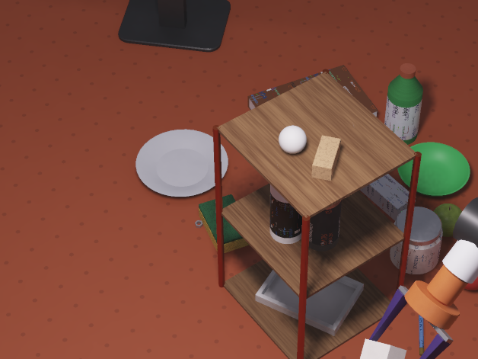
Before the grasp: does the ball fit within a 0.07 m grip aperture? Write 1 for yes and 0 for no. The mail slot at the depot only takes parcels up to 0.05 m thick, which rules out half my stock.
1.
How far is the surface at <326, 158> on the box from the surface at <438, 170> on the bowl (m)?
0.61 m.
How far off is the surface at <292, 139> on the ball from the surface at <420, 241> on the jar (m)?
0.42 m.
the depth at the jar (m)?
2.25 m.
